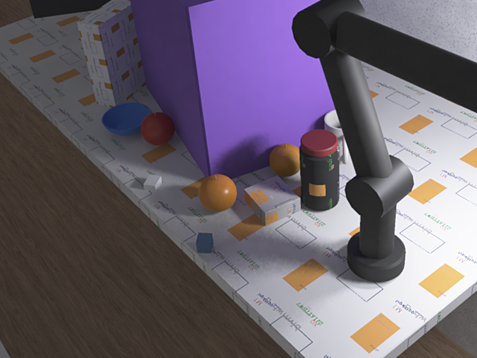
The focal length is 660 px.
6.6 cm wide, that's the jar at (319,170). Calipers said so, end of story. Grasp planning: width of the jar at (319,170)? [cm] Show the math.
Actual span = 6.6 cm (as stated)
So the width is 6.6 cm.
